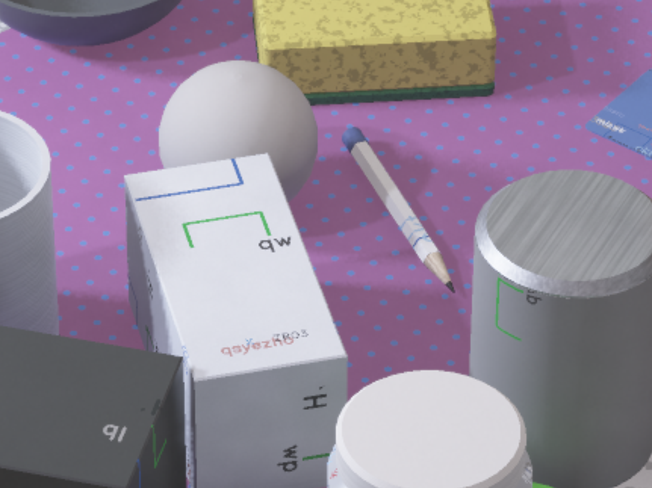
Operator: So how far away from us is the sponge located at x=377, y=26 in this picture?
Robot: 1.72 meters.
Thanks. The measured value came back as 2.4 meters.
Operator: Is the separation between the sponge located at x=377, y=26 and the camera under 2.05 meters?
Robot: Nope.
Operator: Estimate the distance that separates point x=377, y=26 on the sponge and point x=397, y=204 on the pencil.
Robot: 0.13 meters.
